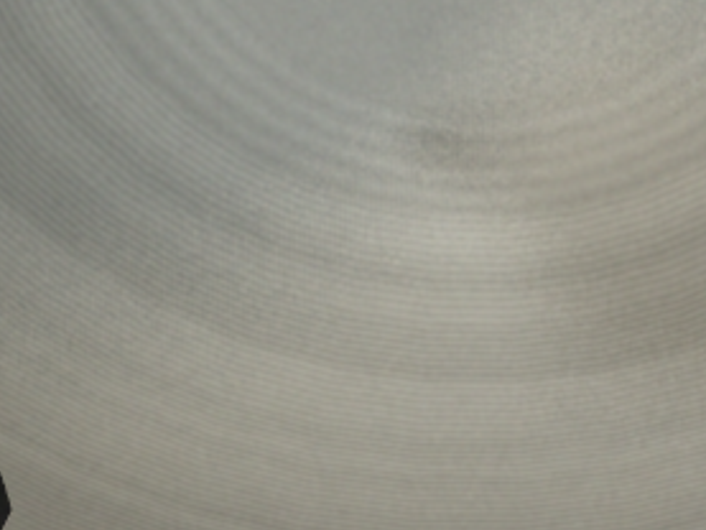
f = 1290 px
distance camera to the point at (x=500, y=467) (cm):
17
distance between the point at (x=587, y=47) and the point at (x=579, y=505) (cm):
5.9
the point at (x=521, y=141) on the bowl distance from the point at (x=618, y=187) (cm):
1.4
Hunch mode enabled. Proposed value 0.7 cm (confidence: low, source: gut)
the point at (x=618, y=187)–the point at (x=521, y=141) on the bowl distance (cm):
1.4
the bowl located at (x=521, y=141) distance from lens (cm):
16.8
